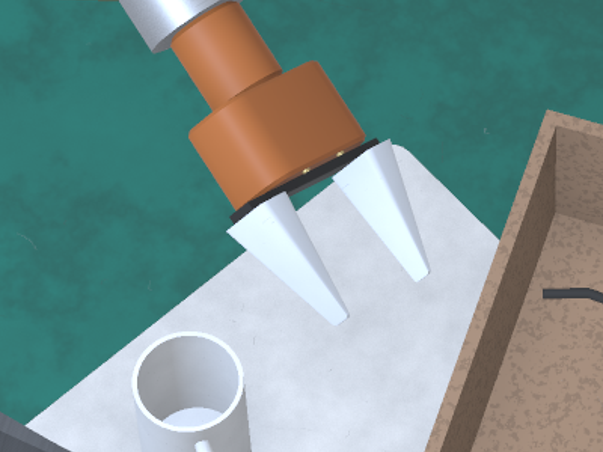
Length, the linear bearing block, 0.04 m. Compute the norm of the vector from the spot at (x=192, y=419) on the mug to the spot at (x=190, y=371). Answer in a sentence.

My estimate is 0.05 m.

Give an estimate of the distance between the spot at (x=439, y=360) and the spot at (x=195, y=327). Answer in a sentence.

The distance is about 0.16 m.

